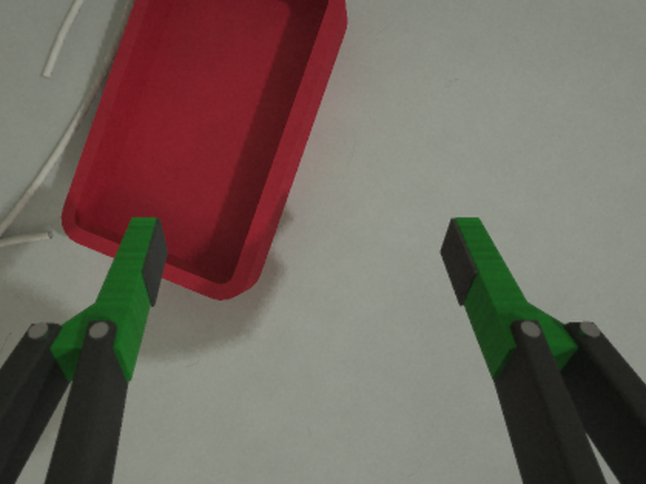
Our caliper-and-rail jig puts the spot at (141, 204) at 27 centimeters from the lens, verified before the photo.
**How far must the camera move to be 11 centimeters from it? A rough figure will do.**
16 centimeters.

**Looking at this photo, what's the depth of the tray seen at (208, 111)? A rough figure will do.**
26 centimeters.

